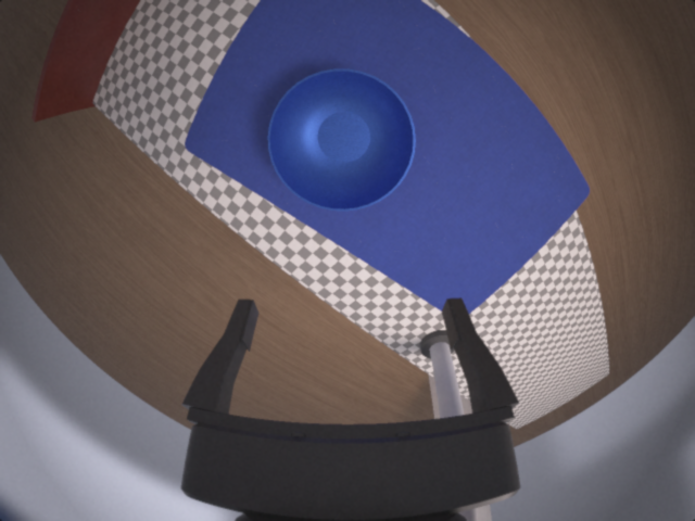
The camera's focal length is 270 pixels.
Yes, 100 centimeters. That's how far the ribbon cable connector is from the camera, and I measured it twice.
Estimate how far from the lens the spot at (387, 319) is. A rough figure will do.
57 centimeters

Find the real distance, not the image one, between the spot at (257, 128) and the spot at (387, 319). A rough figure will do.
45 centimeters

